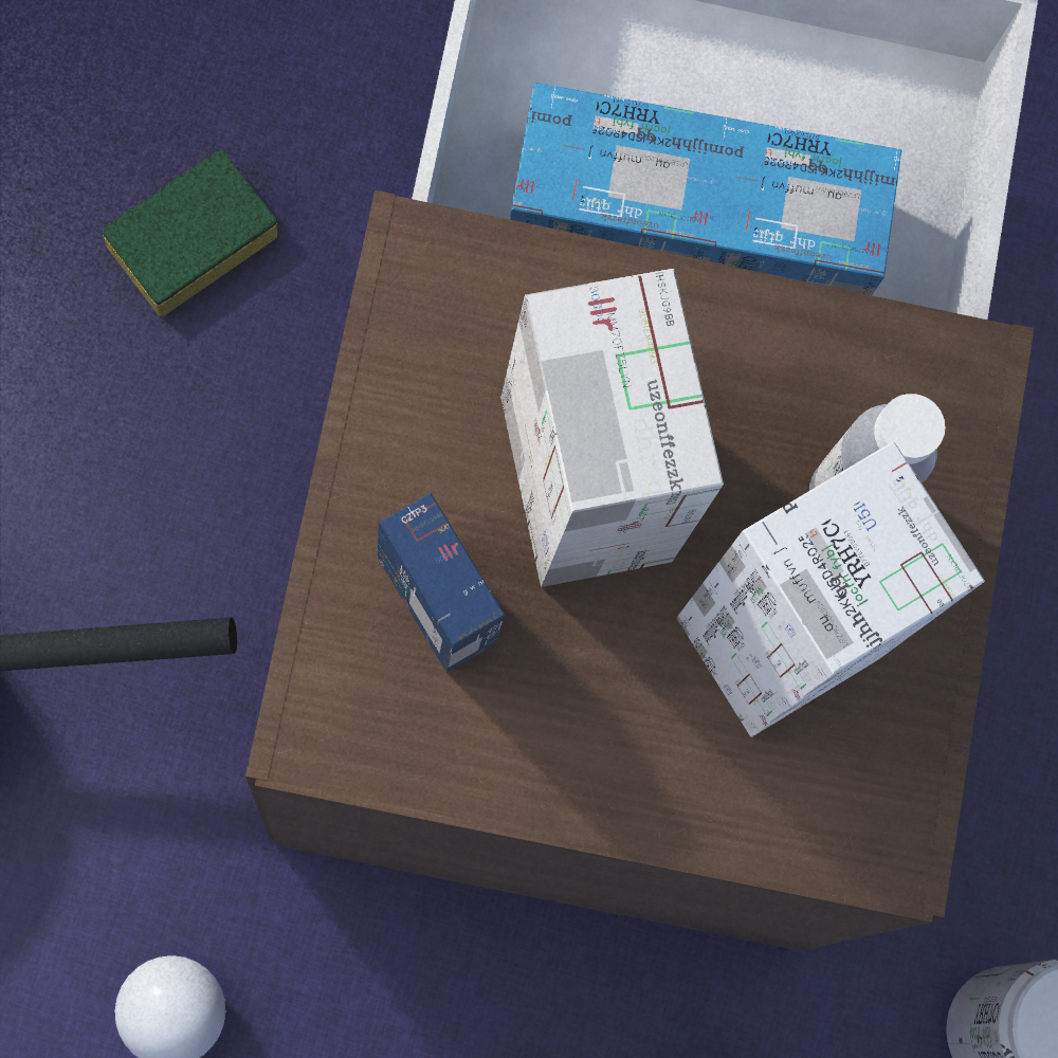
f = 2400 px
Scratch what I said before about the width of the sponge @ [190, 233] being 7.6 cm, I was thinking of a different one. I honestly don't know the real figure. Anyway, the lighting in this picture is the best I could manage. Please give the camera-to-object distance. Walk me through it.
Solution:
Real size ≈ 6.8 cm
Edge pixels: (161, 189), (220, 275)
Size in the image = √((220 - 161)² + (275 - 189)²) = 104 px
Distance from the camera = focal length × real size / size in the image = 2400 × 6.8 / 104 = 156.9 cm
